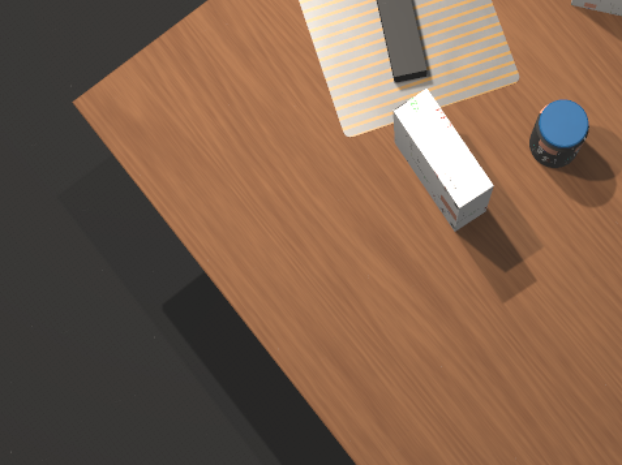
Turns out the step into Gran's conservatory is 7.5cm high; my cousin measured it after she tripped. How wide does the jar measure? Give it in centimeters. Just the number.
8

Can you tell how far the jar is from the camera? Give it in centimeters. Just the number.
198

